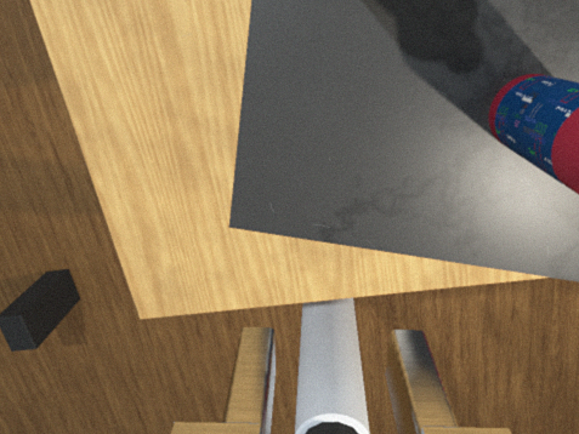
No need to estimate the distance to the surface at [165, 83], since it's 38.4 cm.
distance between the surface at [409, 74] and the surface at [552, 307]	141.1 cm
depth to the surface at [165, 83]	38.4 cm
